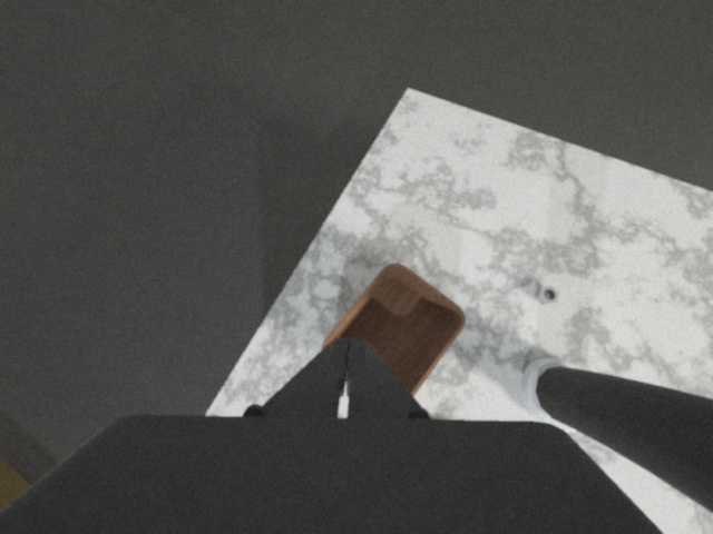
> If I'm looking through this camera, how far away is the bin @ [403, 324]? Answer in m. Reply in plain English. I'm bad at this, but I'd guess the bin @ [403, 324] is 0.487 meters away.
I'd say 0.406 meters.
